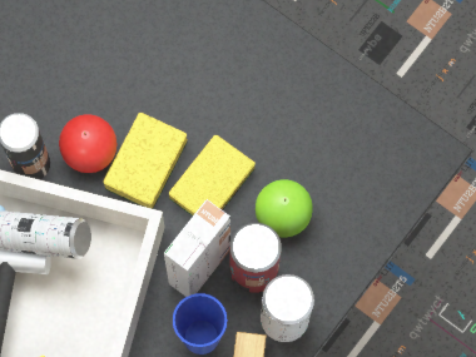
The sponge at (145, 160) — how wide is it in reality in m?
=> ~0.08 meters
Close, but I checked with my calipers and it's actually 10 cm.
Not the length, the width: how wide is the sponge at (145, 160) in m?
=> 0.1 meters
